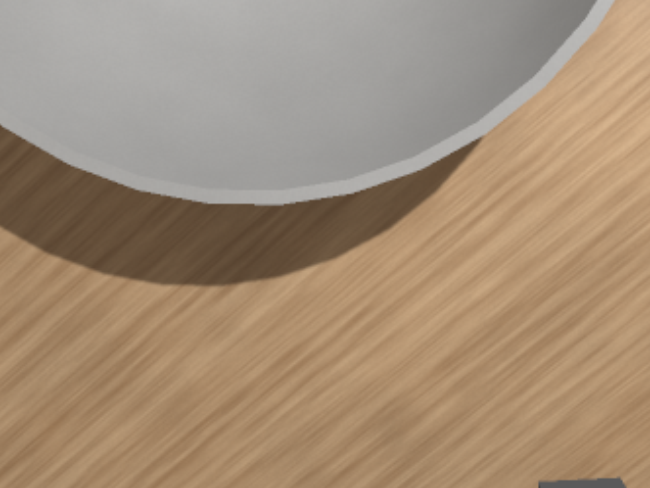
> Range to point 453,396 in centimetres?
approx. 25cm
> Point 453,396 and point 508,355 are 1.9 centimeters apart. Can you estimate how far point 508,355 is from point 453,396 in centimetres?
1.9cm
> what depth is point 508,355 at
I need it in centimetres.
approx. 24cm
